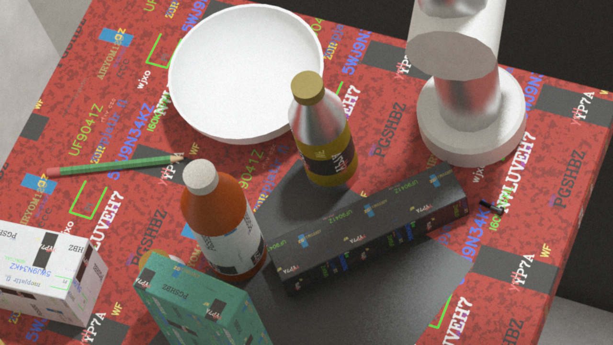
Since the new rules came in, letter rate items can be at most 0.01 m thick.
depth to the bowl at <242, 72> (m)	1.59
